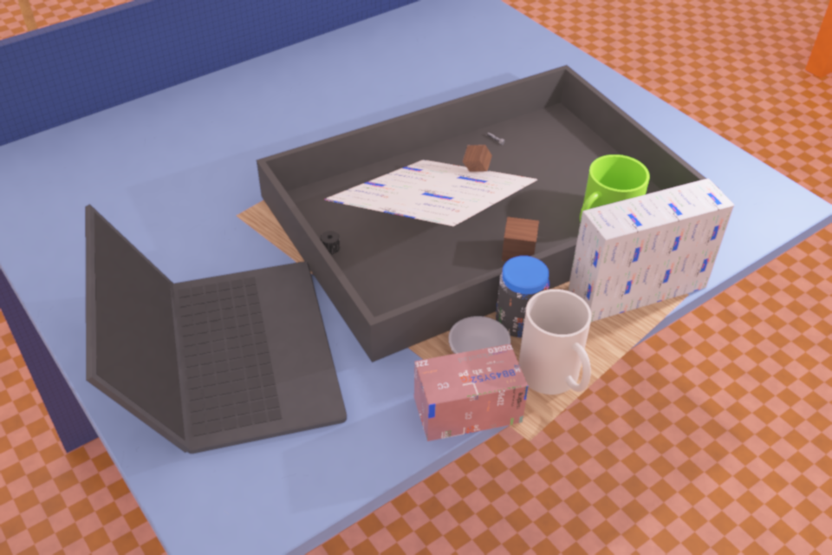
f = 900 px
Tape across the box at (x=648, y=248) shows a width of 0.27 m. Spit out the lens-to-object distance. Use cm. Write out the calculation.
Physical span = 27.0 cm (given)
Endpoints: (572, 270), (726, 230)
Apparent span = √((726 − 572)² + (270 − 230)²) = 159 px
Depth = focal length × physical span / apparent span = 900 × 27.0 / 159 = 152.8 cm
